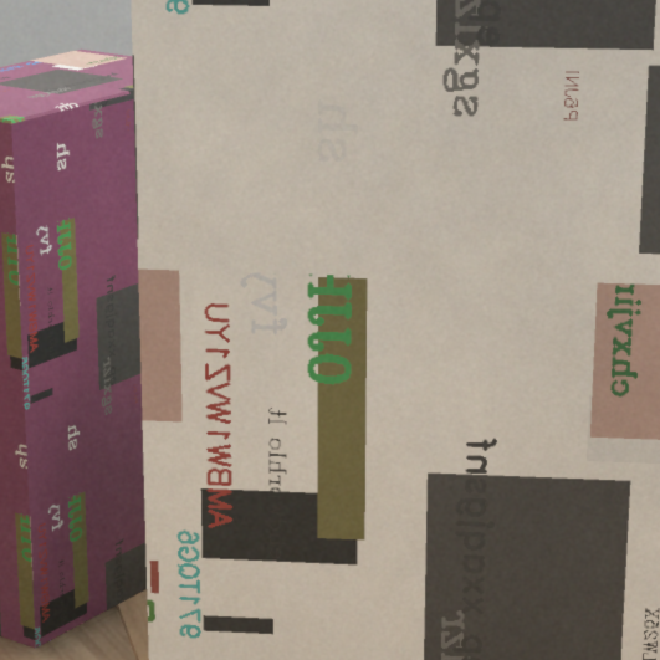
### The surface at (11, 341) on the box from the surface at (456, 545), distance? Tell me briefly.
About 15.4 cm.

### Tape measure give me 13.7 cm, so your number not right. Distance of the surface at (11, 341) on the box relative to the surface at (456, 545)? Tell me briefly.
From what you told me, 13.7 cm.

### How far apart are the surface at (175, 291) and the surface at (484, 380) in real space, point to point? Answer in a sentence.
It comes to 7.6 cm.

